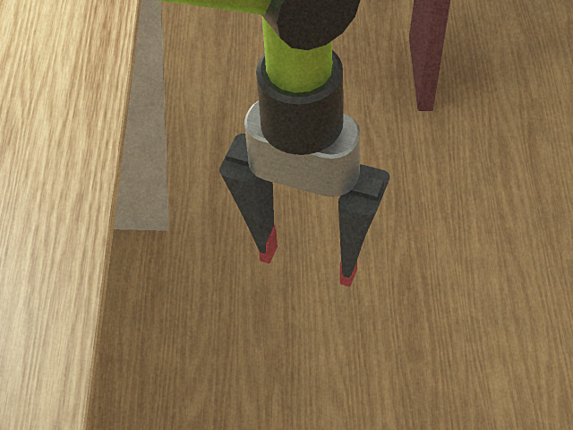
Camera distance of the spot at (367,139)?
Around 248.5 centimetres.

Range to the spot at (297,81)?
Around 76.1 centimetres.

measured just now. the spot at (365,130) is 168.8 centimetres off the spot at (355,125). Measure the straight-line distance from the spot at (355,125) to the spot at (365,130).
168.8 centimetres.

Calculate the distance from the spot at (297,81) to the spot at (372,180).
Around 11.7 centimetres.

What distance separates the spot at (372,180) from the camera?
Around 85.2 centimetres.

